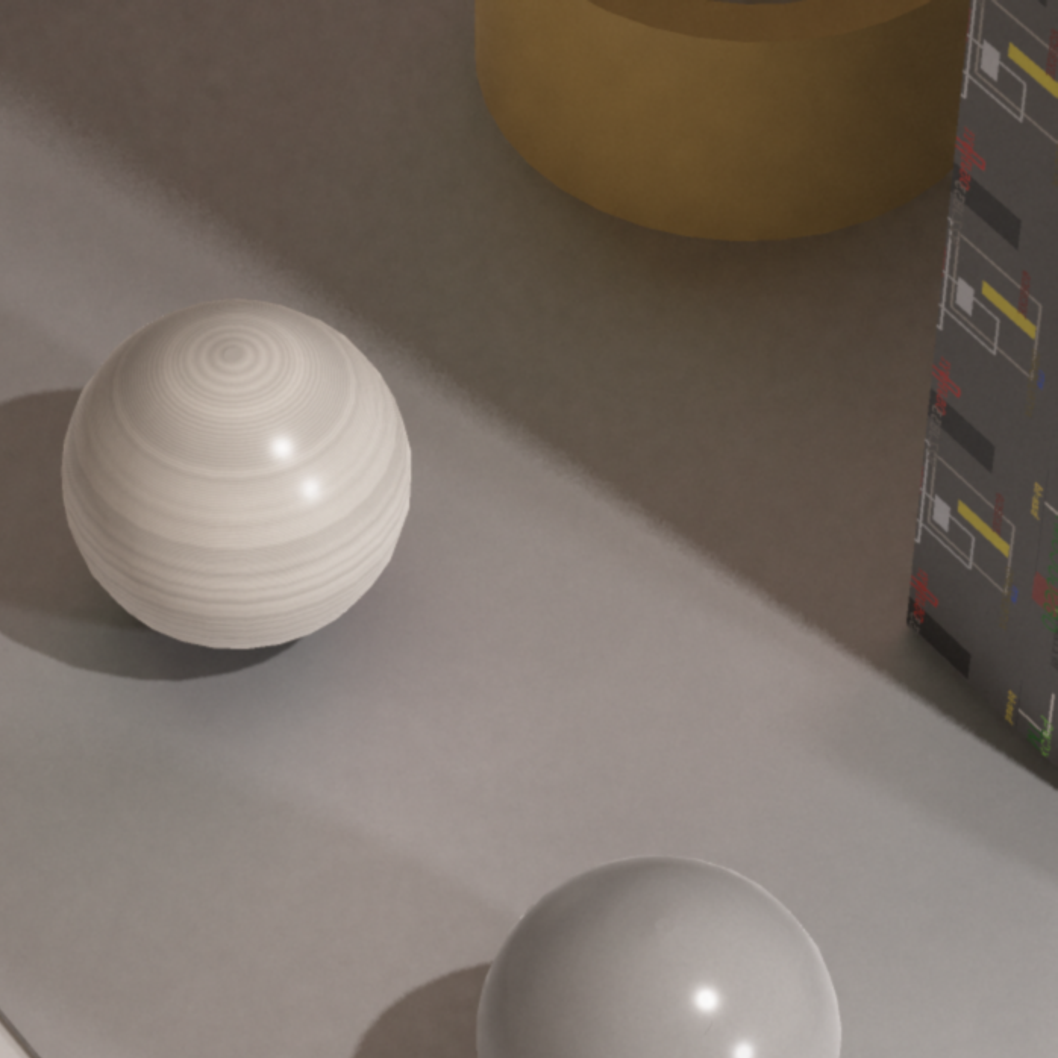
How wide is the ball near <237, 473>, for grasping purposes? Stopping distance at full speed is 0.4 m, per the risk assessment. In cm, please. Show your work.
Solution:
Distance from the camera ≈ 95.7 cm
Edge pixels: (62, 473), (410, 473)
Span in the image = 410 - 62 = 348 px
Focal length ≈ 5960 px
True span = distance from the camera · span in the image / focal length = 95.7 · 348 / 5960 = 5.6 cm
